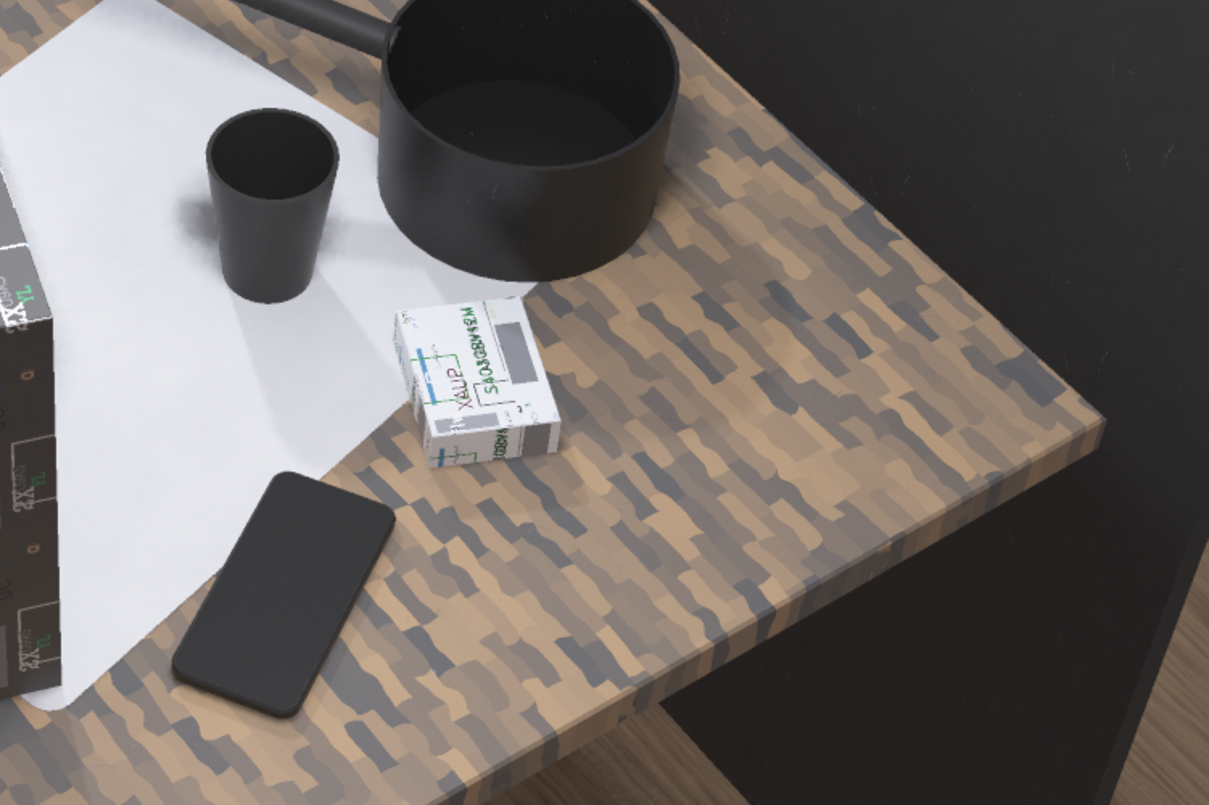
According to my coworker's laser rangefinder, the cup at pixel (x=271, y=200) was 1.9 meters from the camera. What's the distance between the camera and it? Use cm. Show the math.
Distance = 190.0 cm, as given
No estimate is needed, so the answer is 190.0 cm.
